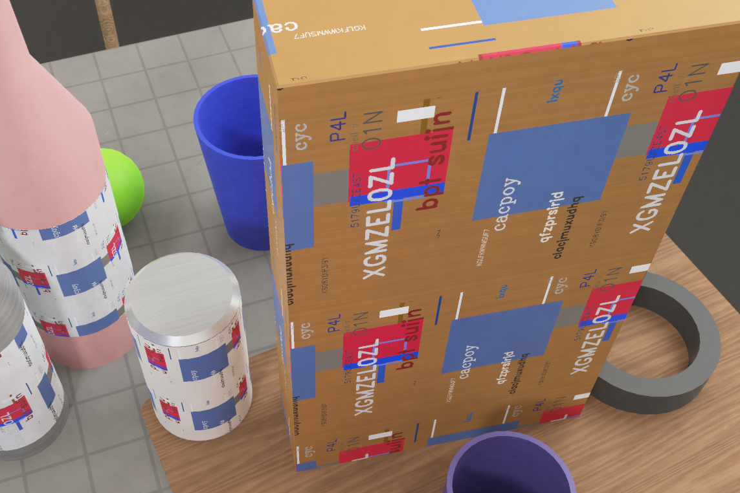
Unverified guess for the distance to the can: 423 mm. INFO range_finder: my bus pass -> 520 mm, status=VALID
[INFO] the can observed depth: 502 mm.
